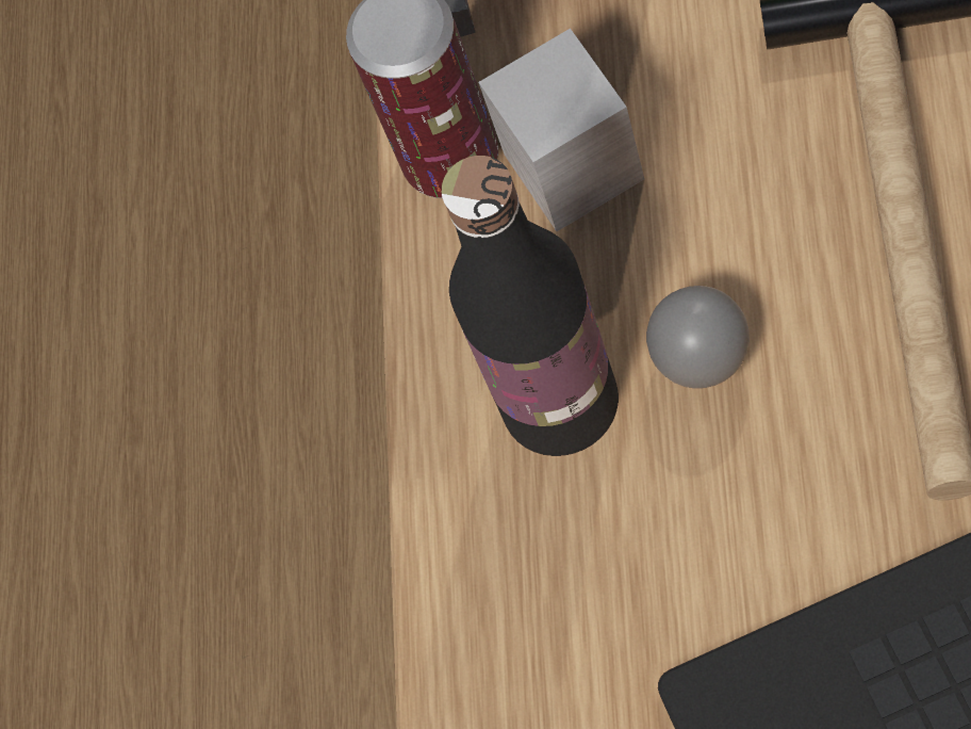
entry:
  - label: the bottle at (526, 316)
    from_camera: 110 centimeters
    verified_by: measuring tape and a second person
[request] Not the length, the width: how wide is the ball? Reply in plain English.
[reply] 5.2 centimeters
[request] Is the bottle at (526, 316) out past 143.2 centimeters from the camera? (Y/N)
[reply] N
